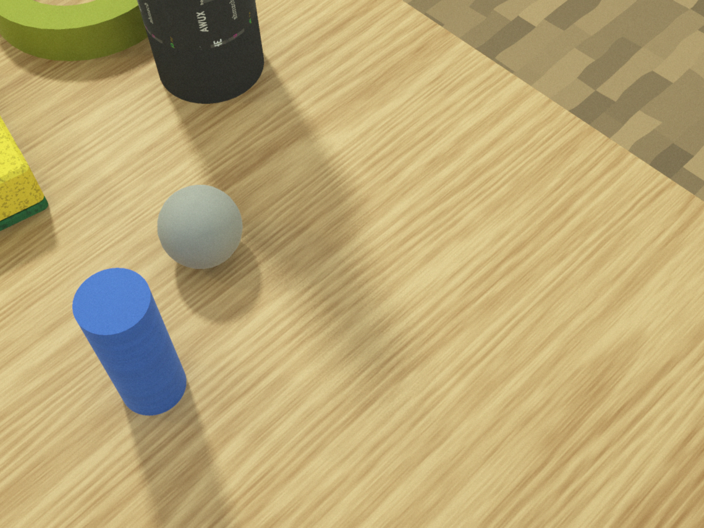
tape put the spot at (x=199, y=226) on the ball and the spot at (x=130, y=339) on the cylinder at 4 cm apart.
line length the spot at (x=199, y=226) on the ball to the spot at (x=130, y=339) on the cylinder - 4 cm
